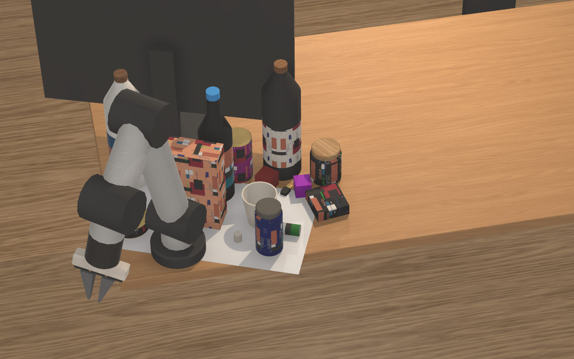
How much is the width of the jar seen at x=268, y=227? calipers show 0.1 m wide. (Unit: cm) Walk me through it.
Real span = 10.0 cm (your figure)
So the width is 10.0 cm.
